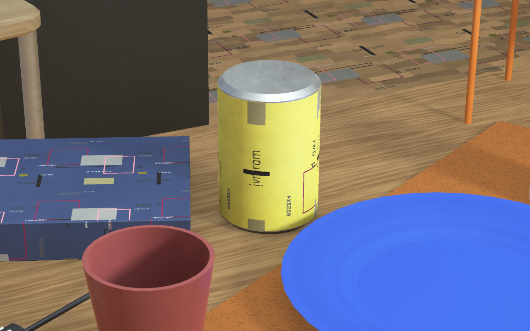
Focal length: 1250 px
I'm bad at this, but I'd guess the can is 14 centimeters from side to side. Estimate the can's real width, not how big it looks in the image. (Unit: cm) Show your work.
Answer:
Distance from the camera ≈ 90.1 cm
Edges: (218, 147), (319, 147)
Size in the image = 319 - 218 = 101 px
Real size = distance from the camera * size in the image / focal length = 90.1 * 101 / 1250 = 7.3 cm
